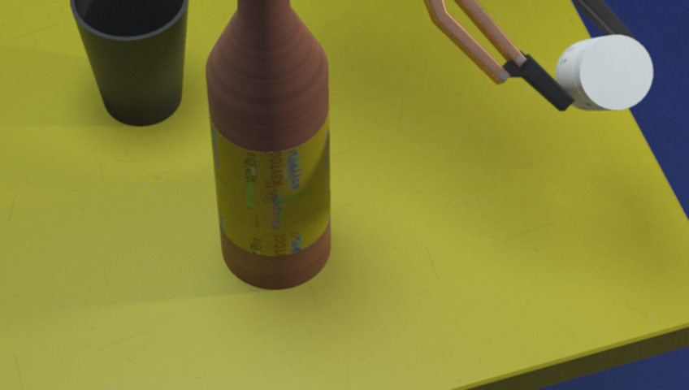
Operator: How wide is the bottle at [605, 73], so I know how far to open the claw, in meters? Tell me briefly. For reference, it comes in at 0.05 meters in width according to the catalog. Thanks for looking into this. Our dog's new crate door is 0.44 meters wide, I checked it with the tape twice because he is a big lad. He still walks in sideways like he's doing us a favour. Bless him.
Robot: Based on your figure, 0.05 meters.
